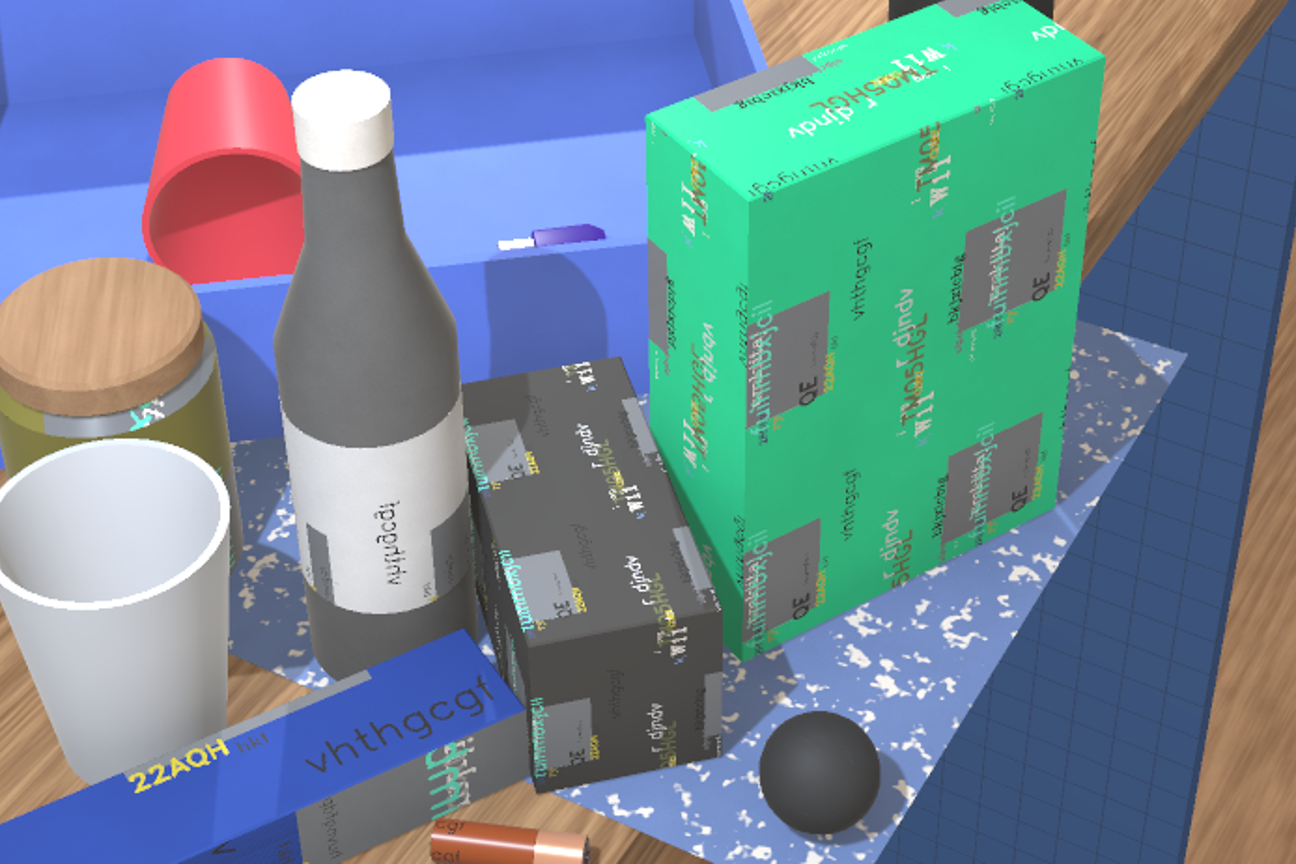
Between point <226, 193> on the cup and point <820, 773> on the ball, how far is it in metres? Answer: 0.422
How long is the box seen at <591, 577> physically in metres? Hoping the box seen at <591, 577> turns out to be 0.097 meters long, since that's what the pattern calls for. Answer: 0.149
